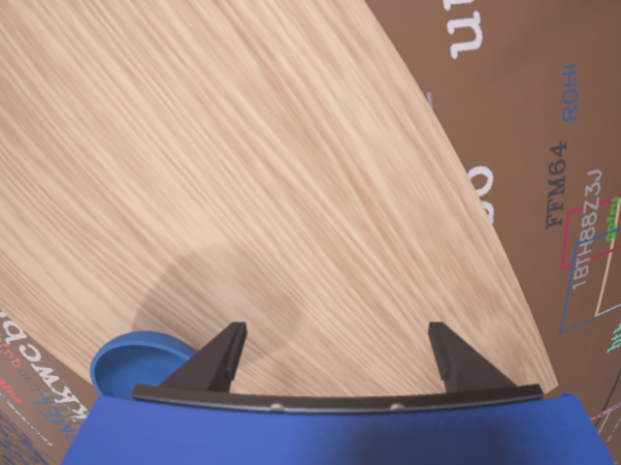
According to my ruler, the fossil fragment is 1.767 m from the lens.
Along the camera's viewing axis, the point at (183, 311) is 0.225 m out.
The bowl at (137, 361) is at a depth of 0.236 m.
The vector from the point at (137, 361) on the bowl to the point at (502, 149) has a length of 0.253 m.
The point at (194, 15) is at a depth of 0.152 m.
